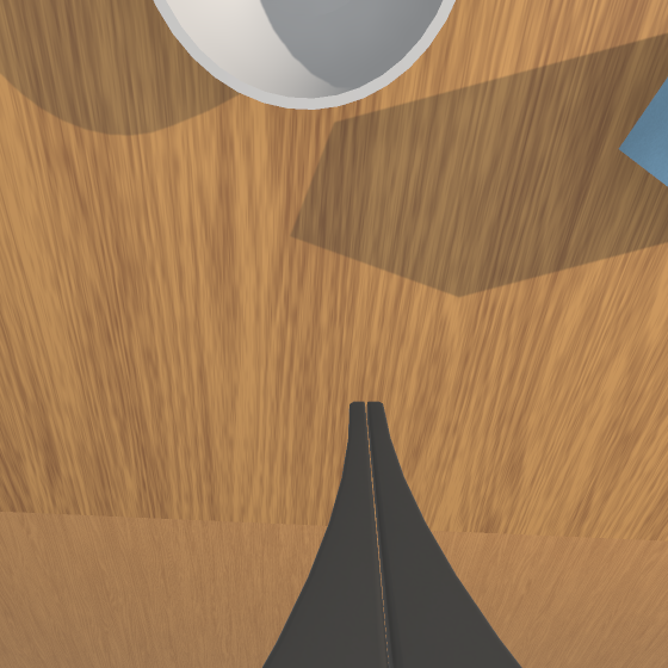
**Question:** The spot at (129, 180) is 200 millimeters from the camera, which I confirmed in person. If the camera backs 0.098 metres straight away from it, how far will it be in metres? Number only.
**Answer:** 0.298

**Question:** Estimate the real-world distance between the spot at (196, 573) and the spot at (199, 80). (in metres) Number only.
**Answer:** 1.879

